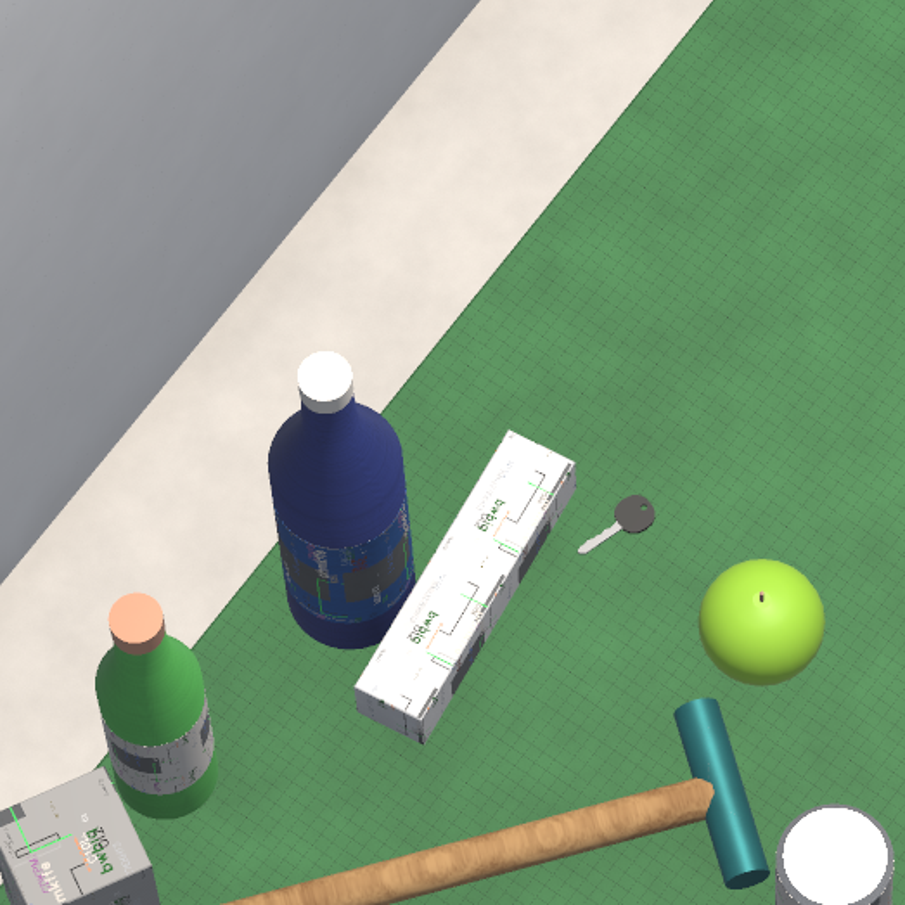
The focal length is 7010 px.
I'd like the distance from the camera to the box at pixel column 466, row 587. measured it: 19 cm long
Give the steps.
Real span = 19.0 cm (from the question)
Opposite edges: (383, 724), (548, 450)
Apparent span = √((548 − 383)² + (724 − 450)²) = 320 px
Depth = focal length × real span / apparent span = 7010 × 19.0 / 320 = 416.2 cm
